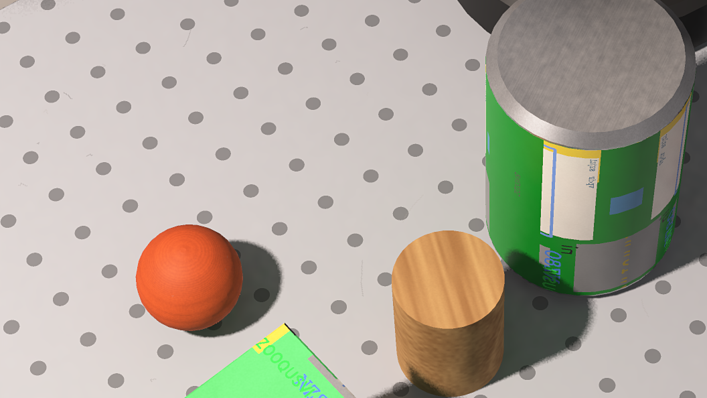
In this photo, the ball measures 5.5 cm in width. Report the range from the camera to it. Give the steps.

Real span = 5.5 cm (your figure)
Edge pixels: (151, 315), (227, 240)
Span in the image = sqrt((227 - 151)**2 + (315 - 240)**2) = 107 px
Focal length ~ 2160 px
Depth = focal length * real span / span in the image = 2160 * 5.5 / 107 = 111.0 cm
